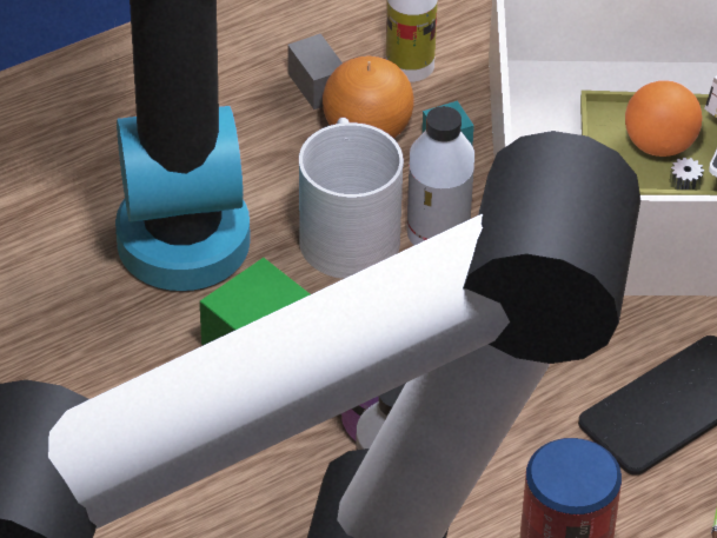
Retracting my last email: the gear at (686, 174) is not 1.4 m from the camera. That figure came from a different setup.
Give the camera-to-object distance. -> 2.35 m
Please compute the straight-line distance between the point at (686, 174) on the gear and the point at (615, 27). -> 0.18 m
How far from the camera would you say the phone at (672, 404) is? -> 2.19 m
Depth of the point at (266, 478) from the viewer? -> 2.15 m
